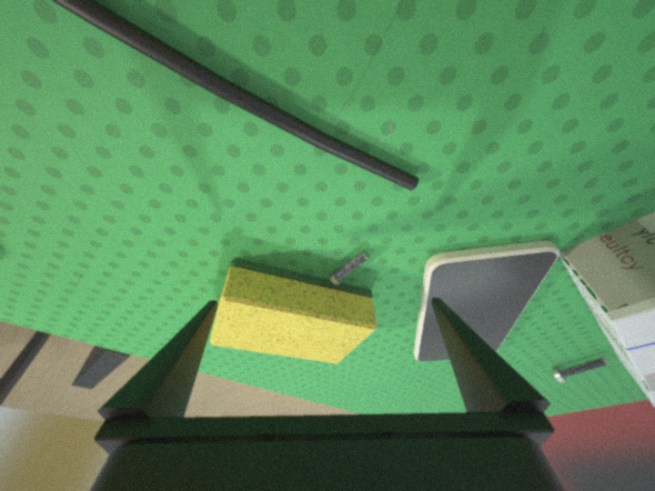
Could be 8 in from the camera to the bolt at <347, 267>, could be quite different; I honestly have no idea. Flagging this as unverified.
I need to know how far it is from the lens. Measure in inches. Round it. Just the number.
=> 7
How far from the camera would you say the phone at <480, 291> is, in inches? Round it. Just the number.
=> 7
